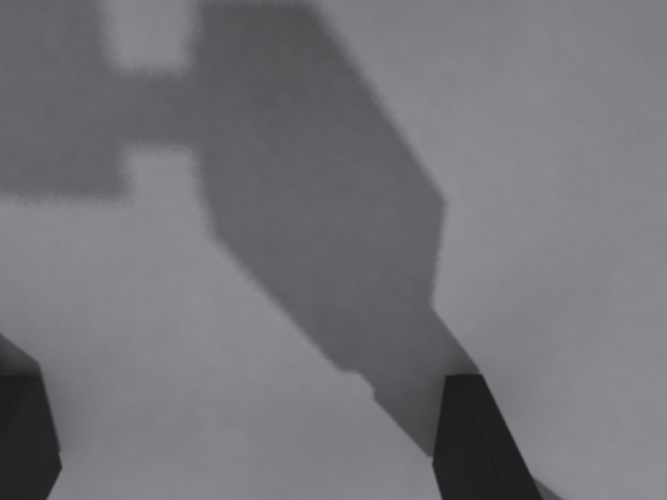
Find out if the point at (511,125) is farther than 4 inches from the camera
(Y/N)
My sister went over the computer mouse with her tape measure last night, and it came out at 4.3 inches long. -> N.
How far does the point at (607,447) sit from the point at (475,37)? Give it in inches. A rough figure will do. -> Roughly 4 inches.
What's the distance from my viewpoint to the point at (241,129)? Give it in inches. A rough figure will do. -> Roughly 3 inches.
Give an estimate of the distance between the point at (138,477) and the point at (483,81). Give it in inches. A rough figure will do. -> Roughly 4 inches.
